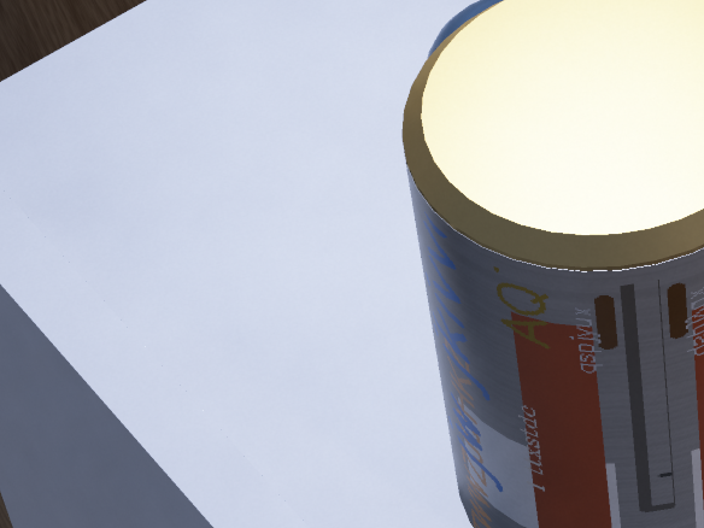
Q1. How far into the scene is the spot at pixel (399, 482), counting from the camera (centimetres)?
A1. 62.3 centimeters

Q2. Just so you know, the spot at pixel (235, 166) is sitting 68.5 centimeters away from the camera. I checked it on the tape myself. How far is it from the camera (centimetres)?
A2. 68.5 centimeters

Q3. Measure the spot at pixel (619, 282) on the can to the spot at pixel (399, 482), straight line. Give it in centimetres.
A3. 11.9 centimeters

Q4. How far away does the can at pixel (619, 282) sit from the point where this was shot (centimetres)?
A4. 51.3 centimeters

